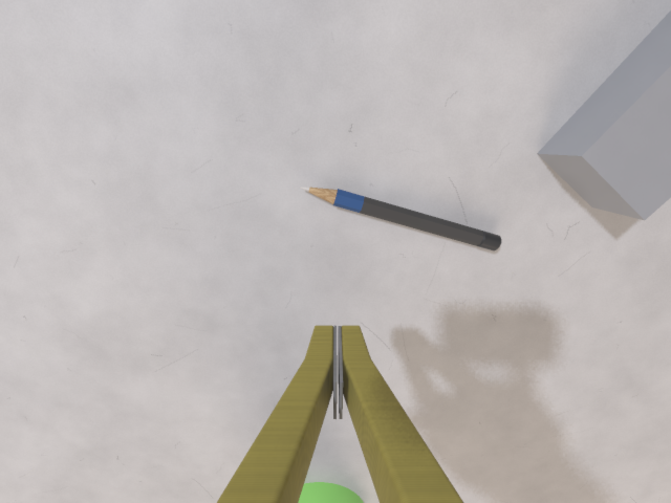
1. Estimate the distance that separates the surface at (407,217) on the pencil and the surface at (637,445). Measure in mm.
301 mm.
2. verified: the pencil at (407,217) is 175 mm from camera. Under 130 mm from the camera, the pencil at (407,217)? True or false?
False.
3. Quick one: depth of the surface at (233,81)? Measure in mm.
158 mm.
